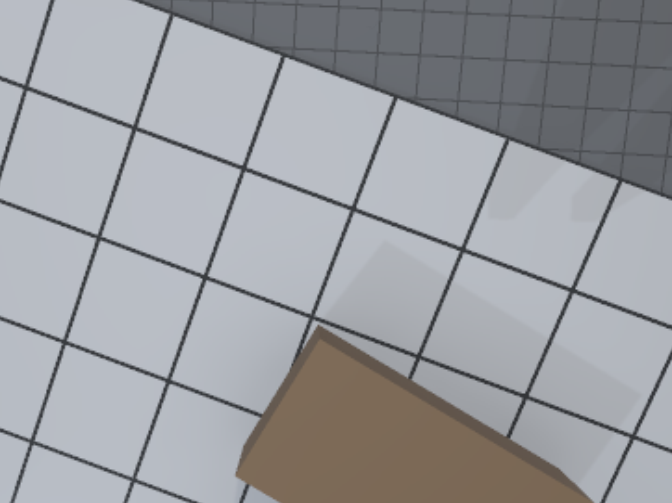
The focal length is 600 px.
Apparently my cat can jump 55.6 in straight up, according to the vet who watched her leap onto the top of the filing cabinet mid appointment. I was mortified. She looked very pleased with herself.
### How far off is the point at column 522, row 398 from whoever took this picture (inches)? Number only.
7.3

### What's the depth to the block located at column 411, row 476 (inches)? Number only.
6.3

